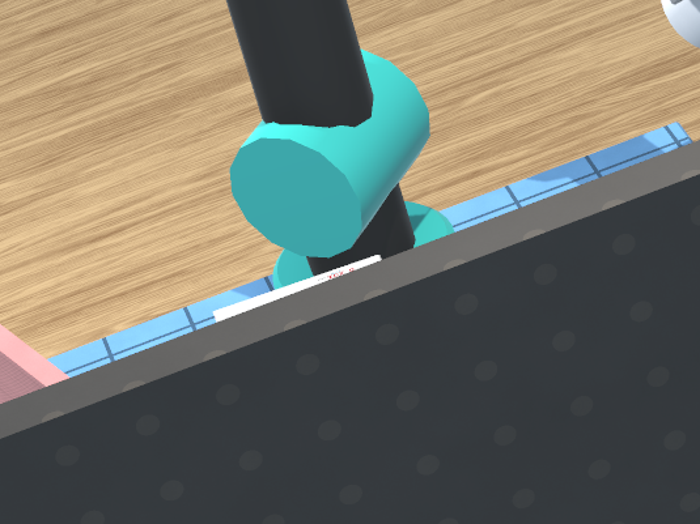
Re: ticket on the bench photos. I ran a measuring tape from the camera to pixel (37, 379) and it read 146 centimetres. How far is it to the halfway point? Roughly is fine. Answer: 73 centimetres
